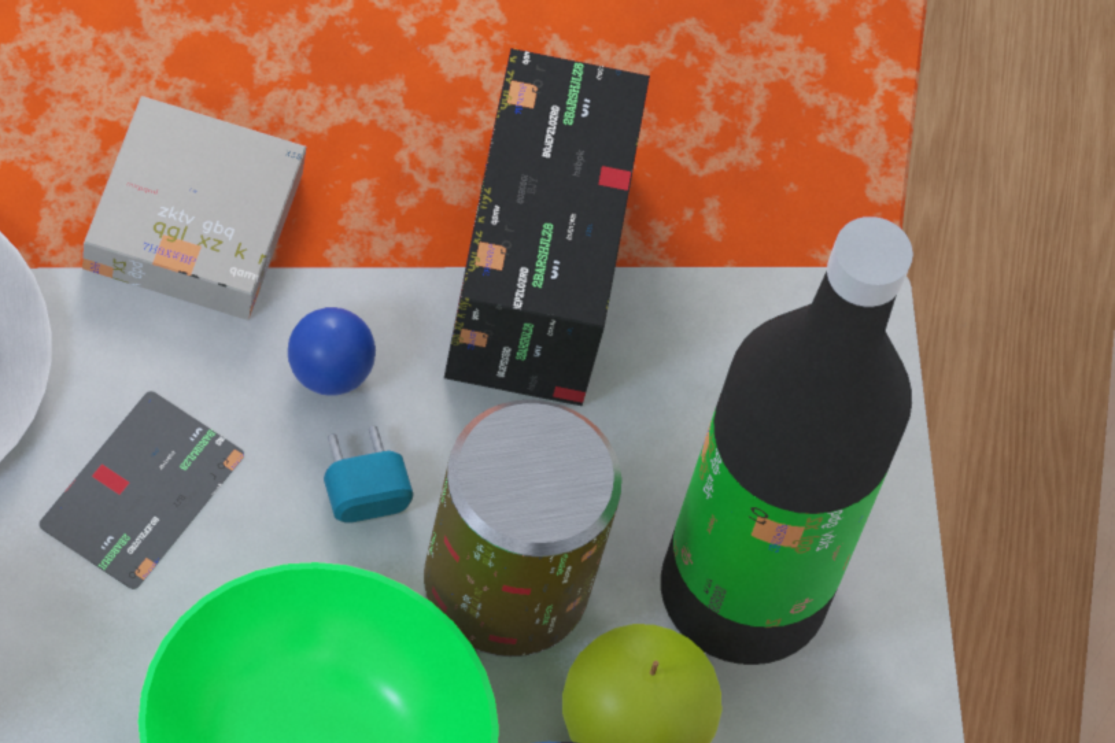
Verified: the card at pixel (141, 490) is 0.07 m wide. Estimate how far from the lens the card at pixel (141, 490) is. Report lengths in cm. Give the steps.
True span = 7.0 cm (your figure)
Edges: (96, 453), (187, 526)
Apparent span = sqrt((187 - 96)^2 + (526 - 453)^2) = 117 px
Focal length: about 4450 px
Distance from the camera = focal length * true span / apparent span = 4450 * 7.0 / 117 = 266.2 cm
